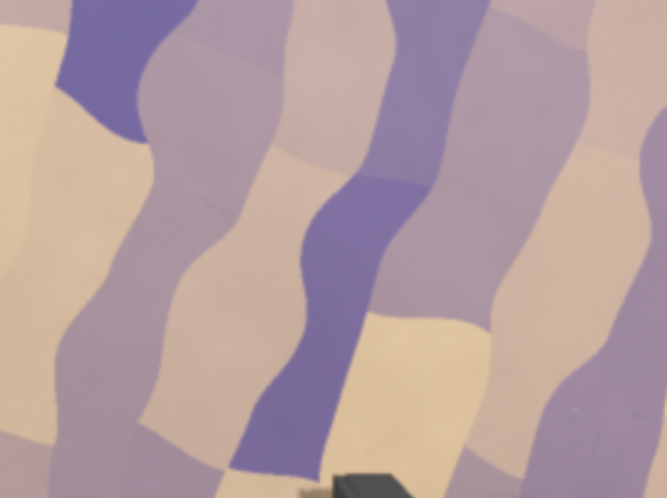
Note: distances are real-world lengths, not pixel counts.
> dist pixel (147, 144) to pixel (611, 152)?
4.6 inches
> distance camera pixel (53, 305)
6.4 inches
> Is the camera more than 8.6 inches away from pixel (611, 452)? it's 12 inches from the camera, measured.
Yes
